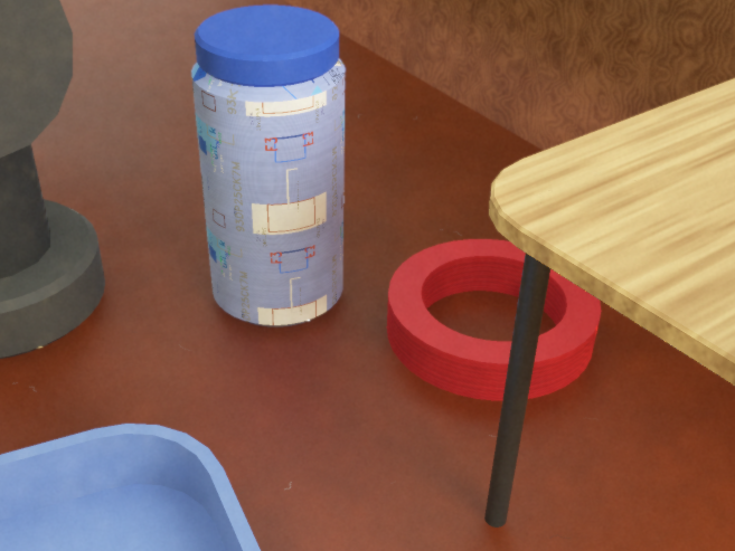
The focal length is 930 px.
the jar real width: 7cm
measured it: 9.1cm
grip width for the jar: 9.1cm
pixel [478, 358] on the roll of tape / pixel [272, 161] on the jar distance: 17.5cm
